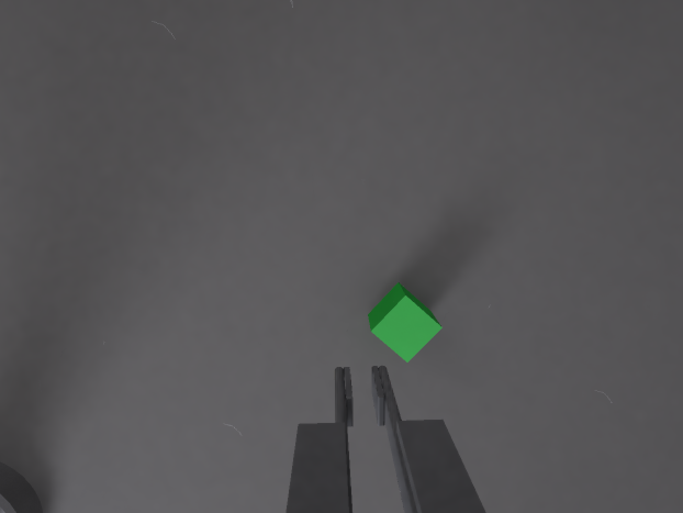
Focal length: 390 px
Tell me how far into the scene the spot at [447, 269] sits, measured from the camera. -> 24.5 cm
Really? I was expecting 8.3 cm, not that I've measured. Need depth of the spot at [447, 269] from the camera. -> 24.5 cm
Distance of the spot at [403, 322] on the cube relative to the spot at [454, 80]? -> 14.1 cm
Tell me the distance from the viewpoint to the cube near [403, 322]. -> 22.1 cm
